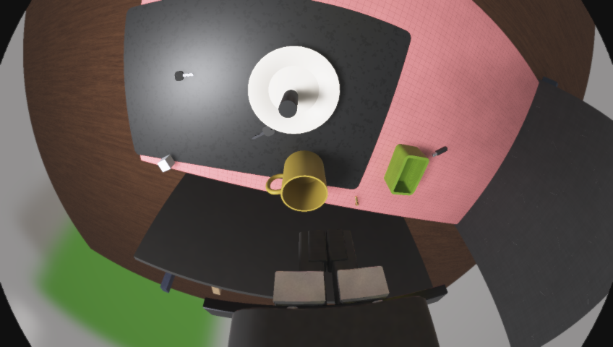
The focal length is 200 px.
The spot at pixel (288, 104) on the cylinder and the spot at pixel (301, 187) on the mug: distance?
Close to 22.5 cm.
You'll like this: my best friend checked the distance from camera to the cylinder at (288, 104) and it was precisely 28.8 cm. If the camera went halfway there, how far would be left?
It works out to 14.4 cm.
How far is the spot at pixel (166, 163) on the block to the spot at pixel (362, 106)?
I get 46.6 cm.
